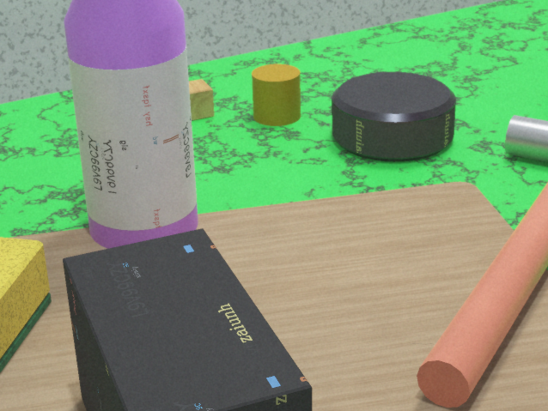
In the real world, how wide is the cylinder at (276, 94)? Something like 3.4 cm.
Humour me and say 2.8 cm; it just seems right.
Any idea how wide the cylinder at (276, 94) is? roughly 3.4 cm
